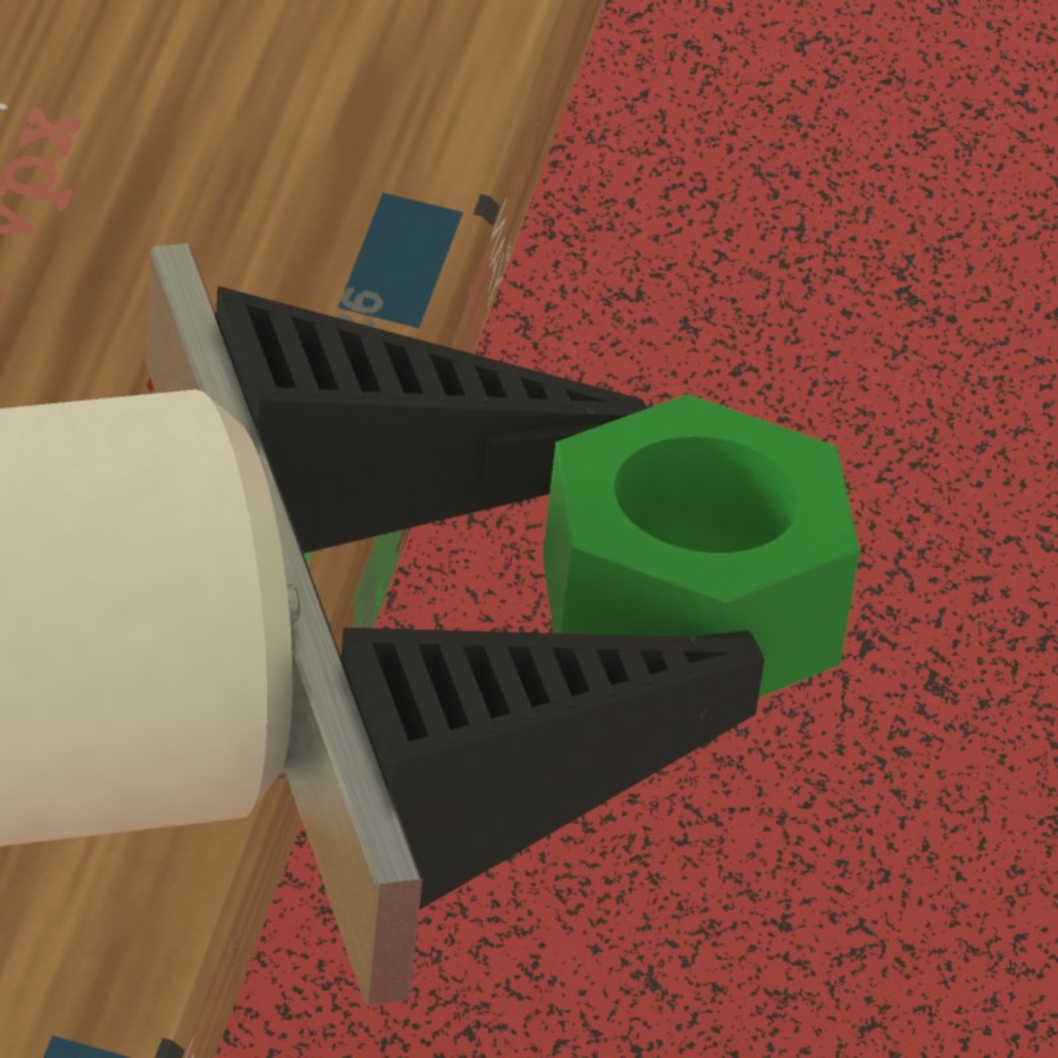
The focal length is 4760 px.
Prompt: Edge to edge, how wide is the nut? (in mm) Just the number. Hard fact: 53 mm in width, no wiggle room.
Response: 53

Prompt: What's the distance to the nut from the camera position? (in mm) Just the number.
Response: 819

